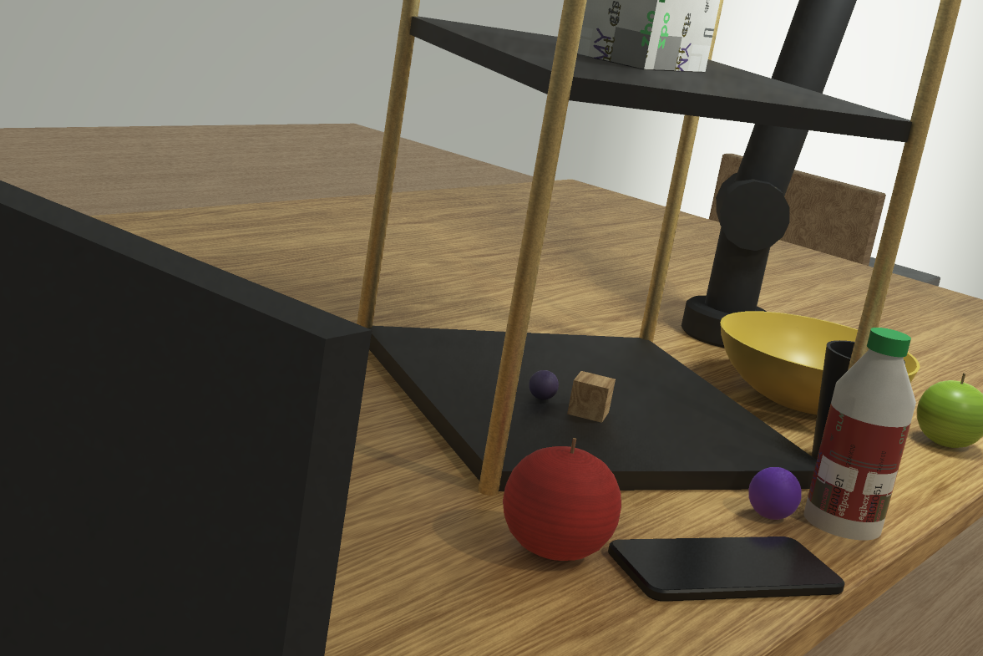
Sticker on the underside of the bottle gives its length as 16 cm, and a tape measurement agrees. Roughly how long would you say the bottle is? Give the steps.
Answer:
Actual size = 16.0 cm (your figure)
Answer: 16.0 cm
